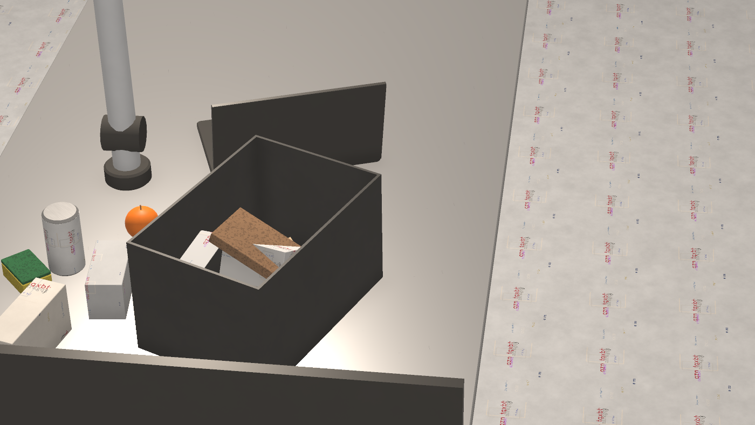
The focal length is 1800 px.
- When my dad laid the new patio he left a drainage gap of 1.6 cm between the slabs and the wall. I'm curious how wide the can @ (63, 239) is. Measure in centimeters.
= 6
